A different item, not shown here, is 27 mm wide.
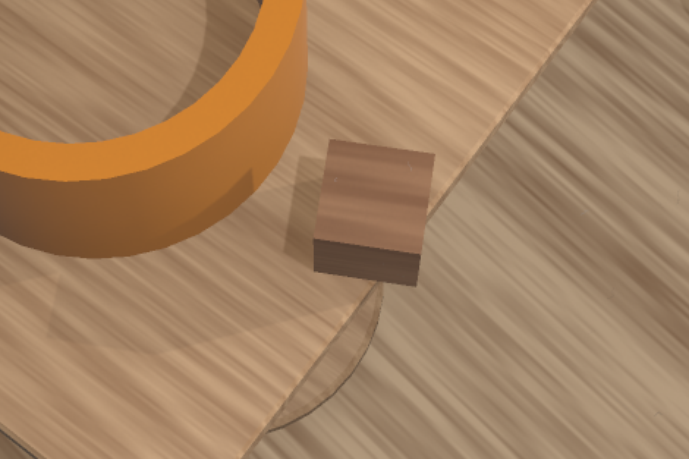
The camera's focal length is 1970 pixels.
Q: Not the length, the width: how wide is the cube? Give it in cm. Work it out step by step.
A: Distance ≈ 40.4 cm
Edge pixels: (318, 205), (425, 220)
Size in the image = √((425 - 318)² + (220 - 205)²) = 108 px
Real size = distance × size in the image / focal length = 40.4 × 108 / 1970 = 2.2 cm
